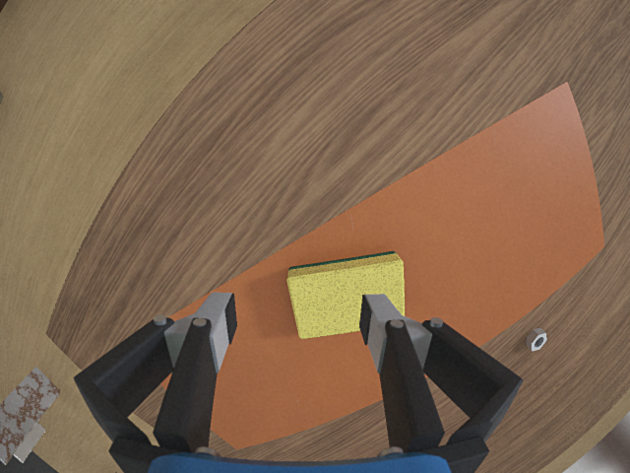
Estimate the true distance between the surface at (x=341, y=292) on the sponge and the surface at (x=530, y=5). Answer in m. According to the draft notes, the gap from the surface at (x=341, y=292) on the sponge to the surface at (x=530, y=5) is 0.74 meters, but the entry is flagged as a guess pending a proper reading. 0.36 meters
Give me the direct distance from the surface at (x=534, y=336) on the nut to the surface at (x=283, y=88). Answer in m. 0.39 meters
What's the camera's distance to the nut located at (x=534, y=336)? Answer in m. 0.28 meters
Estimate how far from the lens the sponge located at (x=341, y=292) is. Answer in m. 0.24 meters
